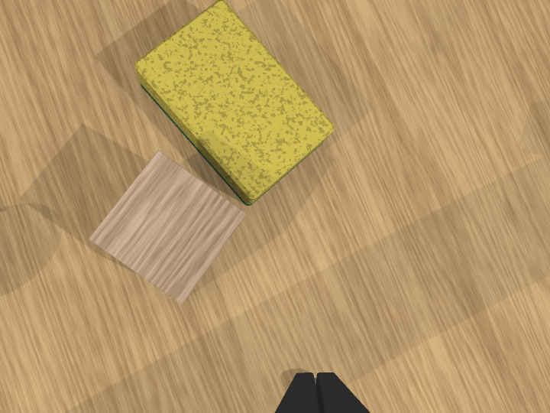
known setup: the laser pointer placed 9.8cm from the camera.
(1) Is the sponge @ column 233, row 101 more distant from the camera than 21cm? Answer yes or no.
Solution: yes
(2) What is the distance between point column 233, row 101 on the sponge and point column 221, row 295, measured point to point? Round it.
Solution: 11cm
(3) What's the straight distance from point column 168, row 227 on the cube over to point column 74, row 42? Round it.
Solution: 14cm
